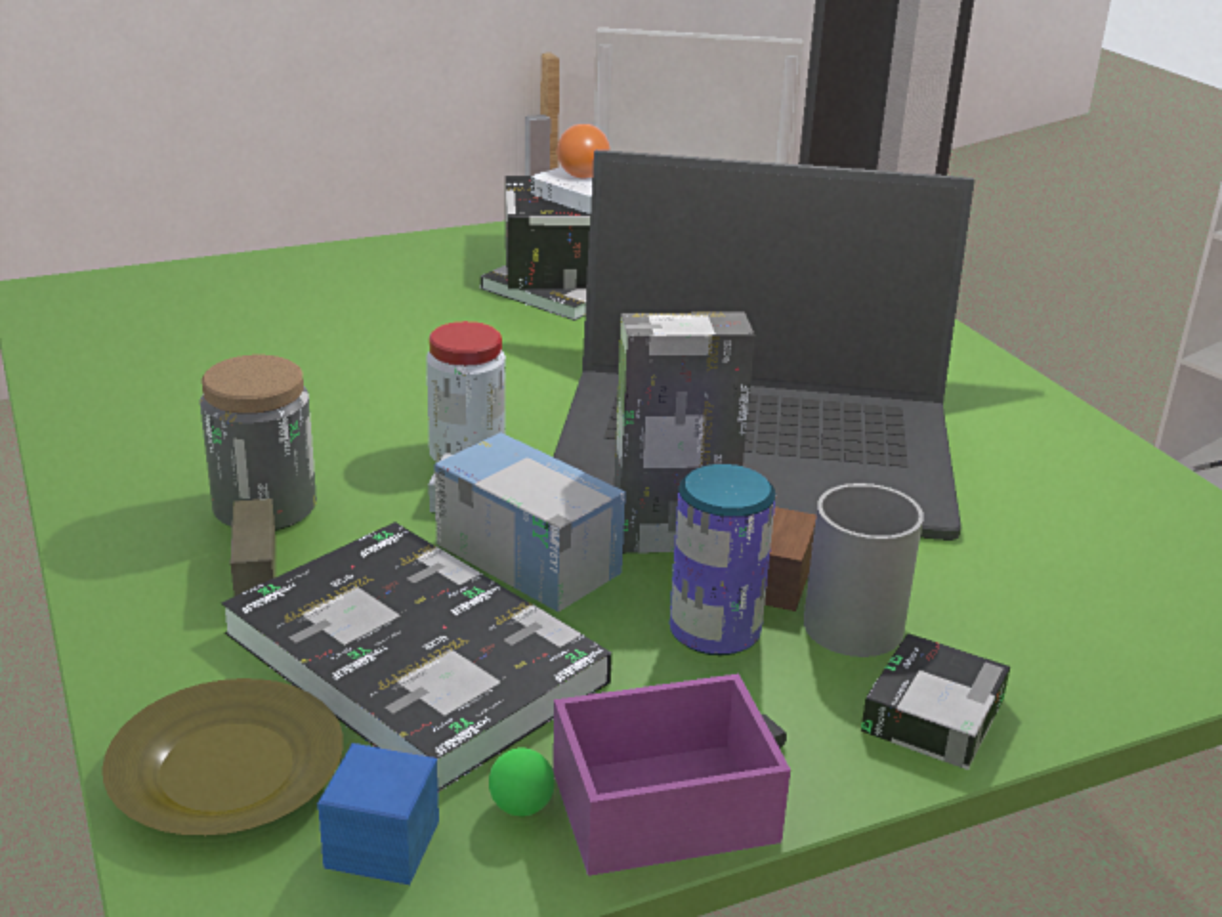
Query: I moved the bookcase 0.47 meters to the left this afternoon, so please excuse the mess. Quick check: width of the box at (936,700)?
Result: ~0.08 meters.
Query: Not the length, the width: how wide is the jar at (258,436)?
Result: ~0.08 meters.
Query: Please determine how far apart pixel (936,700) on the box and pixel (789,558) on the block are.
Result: ~0.16 meters.
